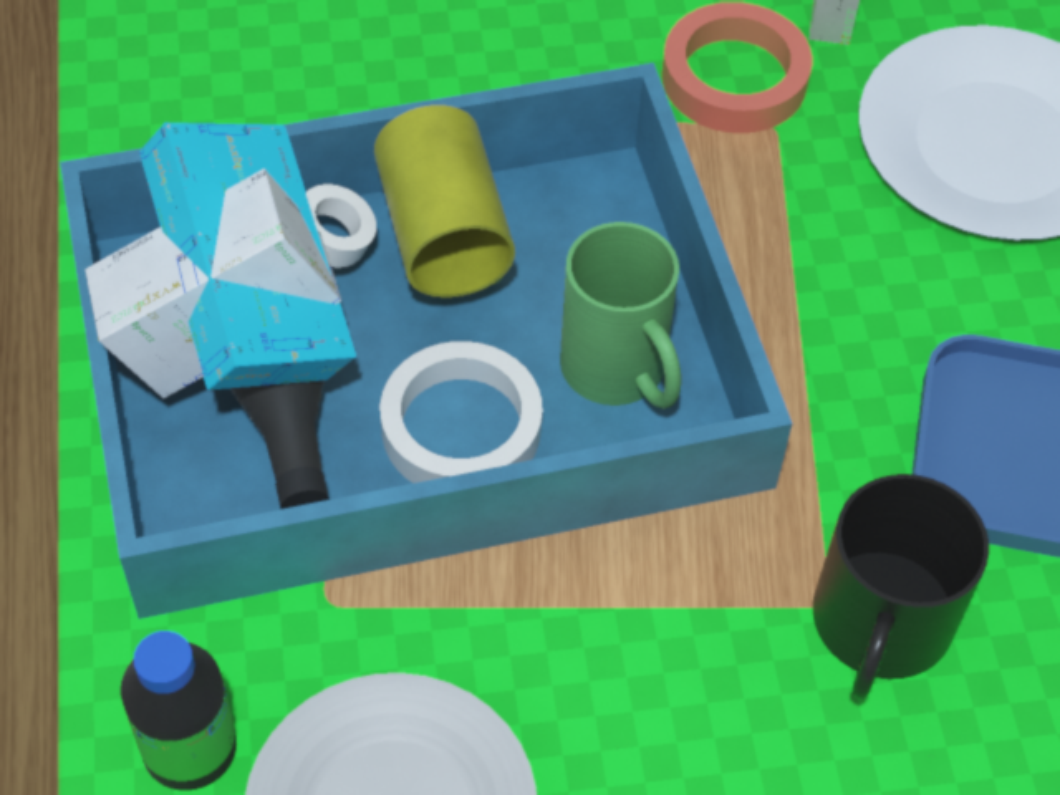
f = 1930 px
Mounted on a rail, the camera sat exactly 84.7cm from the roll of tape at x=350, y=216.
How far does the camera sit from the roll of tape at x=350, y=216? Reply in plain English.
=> The z-distance from the camera to the roll of tape at x=350, y=216 is 84.7cm.
